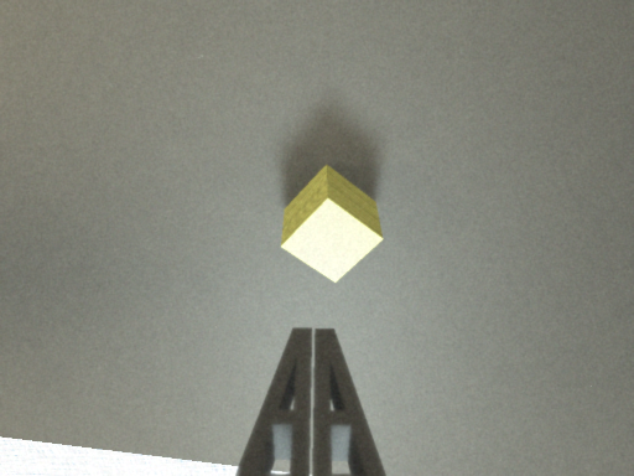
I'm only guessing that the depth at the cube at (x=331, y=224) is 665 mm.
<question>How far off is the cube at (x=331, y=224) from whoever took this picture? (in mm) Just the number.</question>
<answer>168</answer>
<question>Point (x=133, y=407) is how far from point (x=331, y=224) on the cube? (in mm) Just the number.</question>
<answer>158</answer>
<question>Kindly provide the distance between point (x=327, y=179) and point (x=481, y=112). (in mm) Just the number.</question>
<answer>55</answer>
